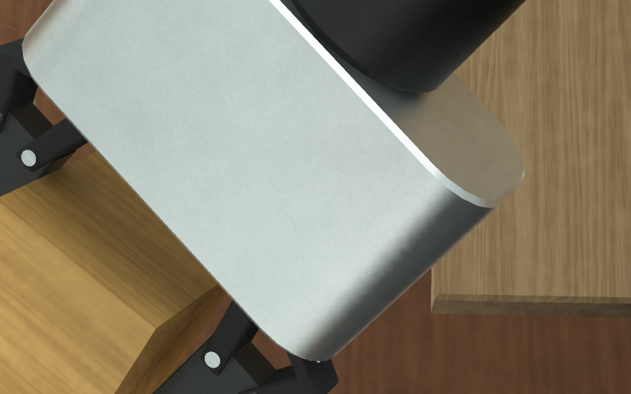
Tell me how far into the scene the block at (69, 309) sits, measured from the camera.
I'd estimate 40.4 centimeters.
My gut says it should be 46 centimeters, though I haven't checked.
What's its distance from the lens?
40.4 centimeters.
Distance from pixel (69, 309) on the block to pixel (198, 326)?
~5.2 centimeters
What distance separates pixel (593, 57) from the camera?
Pixel (593, 57) sits about 58.4 centimeters away.
